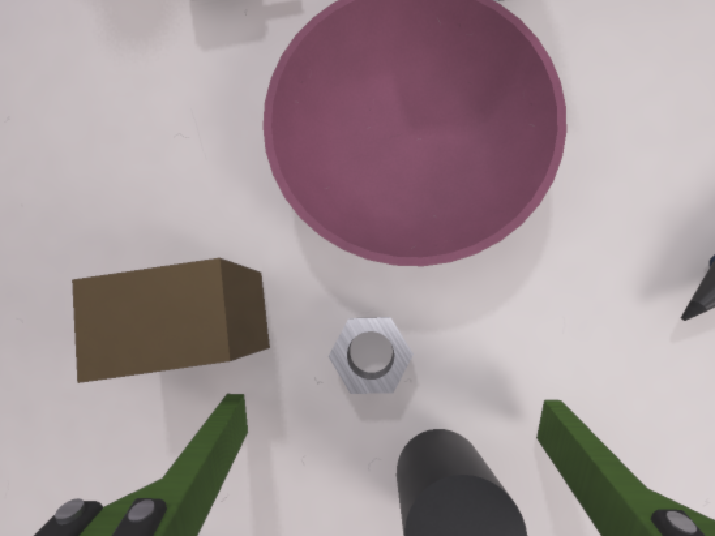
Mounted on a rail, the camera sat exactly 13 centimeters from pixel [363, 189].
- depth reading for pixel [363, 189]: 13 centimeters
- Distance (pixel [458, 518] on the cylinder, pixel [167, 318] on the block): 9.8 centimeters
